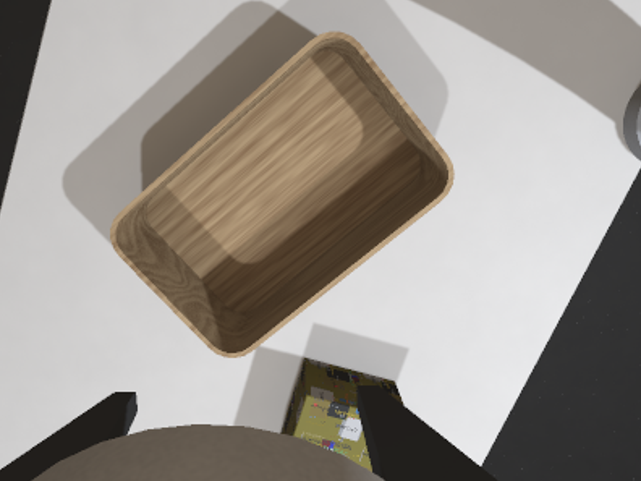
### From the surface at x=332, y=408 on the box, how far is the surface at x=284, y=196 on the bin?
19.1 cm

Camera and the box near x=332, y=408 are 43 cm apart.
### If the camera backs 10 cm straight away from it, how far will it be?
53 cm

